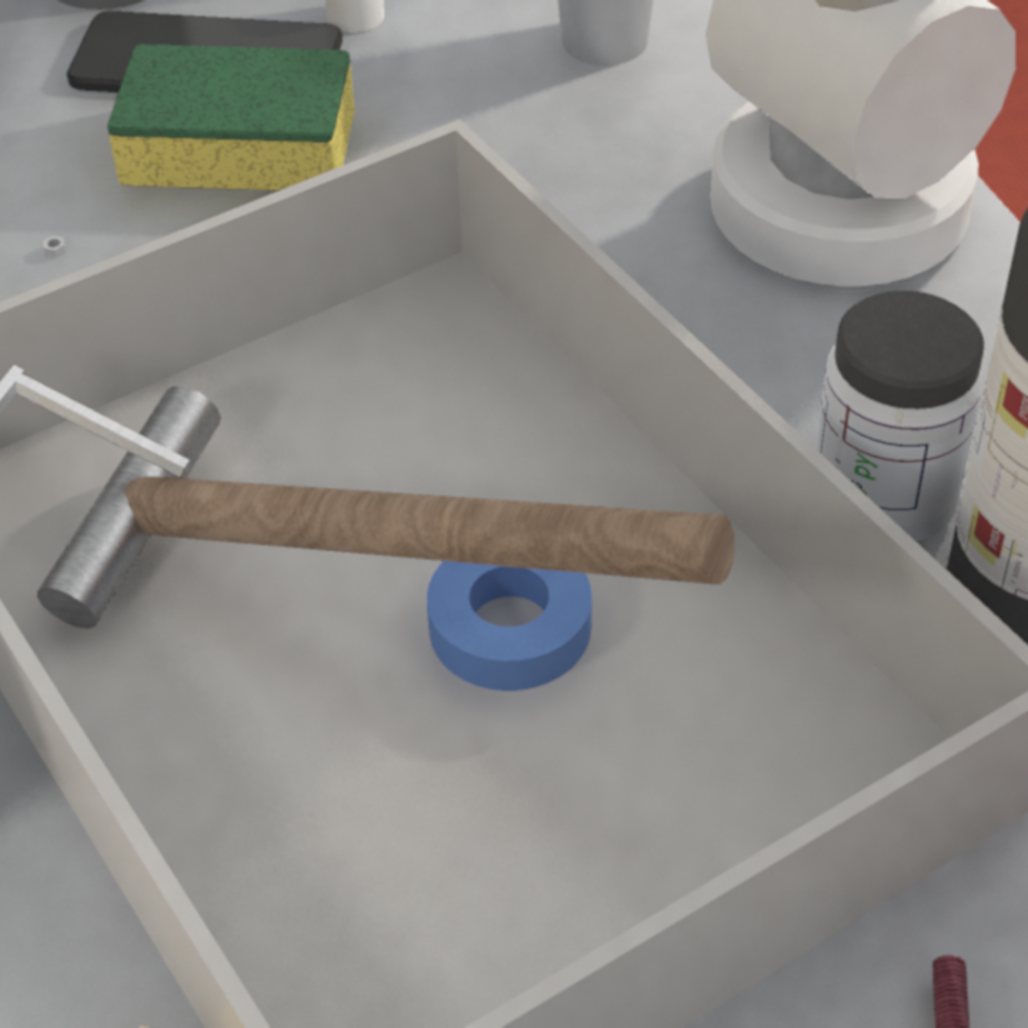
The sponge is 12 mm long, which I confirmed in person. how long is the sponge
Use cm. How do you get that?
12 mm can't be right, so I'll go by the picture.
Distance ≈ 100.1 cm
Edge pixels: (110, 114), (352, 121)
Span in the image = √((352 - 110)² + (121 - 114)²) = 242 px
Focal length ≈ 1990 px
Actual span = distance · span in the image / focal length = 100.1 · 242 / 1990 = 12.2 cm
